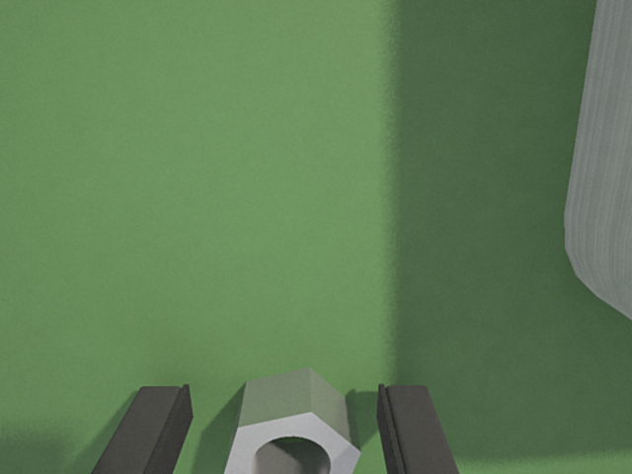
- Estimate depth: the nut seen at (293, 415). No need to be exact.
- 5 inches
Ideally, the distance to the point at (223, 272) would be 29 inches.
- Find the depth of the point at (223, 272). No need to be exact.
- 5 inches
